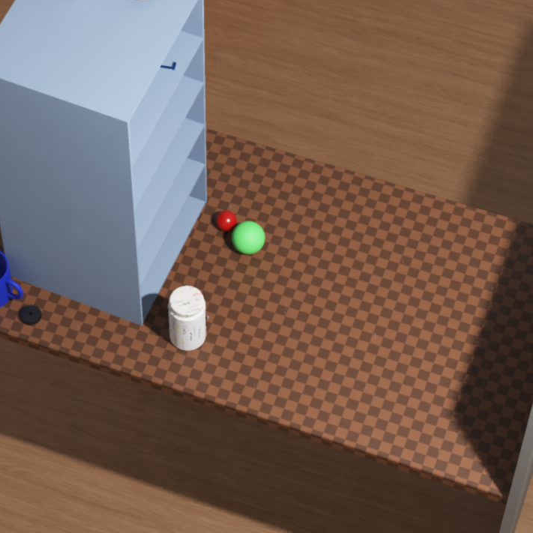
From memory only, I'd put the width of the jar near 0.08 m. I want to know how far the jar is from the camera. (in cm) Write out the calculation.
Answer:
Actual size ≈ 7.0 cm
Opposite edges: (169, 317), (205, 317)
Size in the image = 205 - 169 = 36 px
Focal length ≈ 1970 px
Distance = focal length * actual size / size in the image = 1970 * 7.0 / 36 = 383.1 cm
